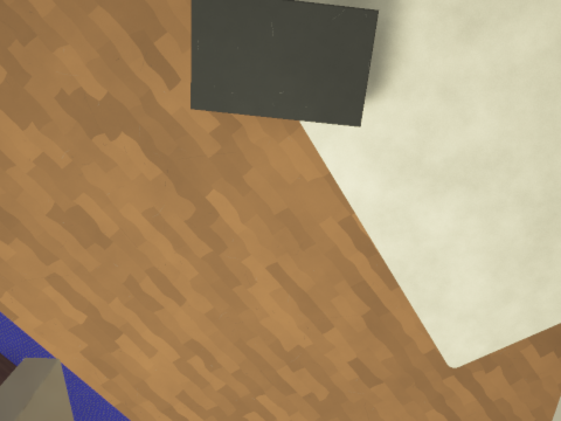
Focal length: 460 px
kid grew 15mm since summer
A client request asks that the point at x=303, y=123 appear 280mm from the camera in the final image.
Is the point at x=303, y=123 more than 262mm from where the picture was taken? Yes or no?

yes

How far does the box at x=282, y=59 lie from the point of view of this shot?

302mm

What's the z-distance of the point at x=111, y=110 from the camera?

374mm

